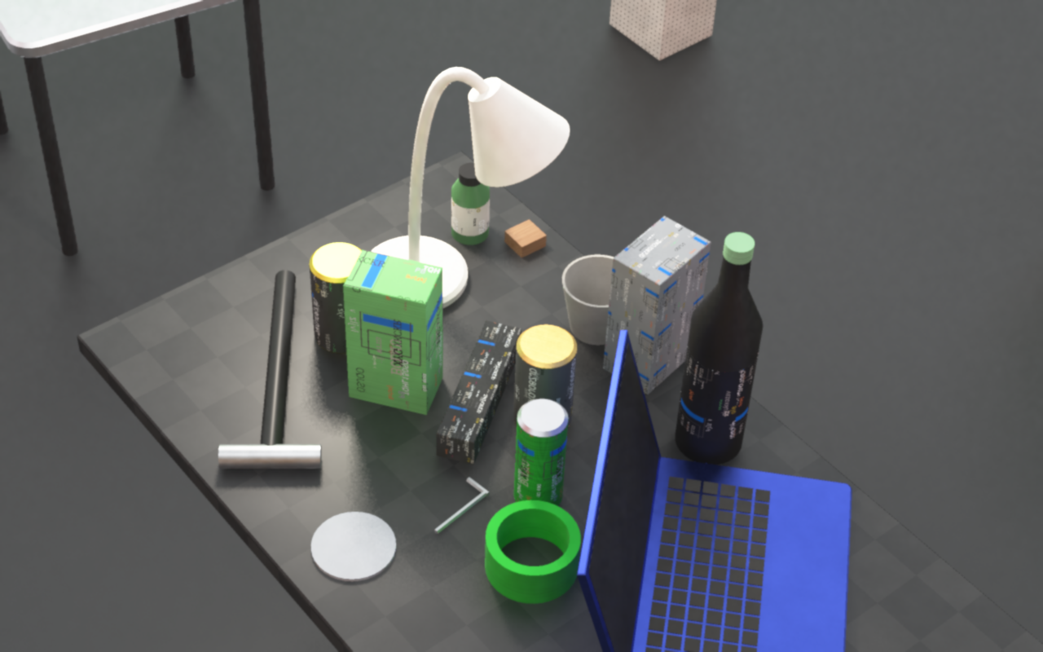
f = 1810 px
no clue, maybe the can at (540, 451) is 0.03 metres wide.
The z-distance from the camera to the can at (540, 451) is 1.88 metres.
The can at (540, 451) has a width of 0.05 metres.
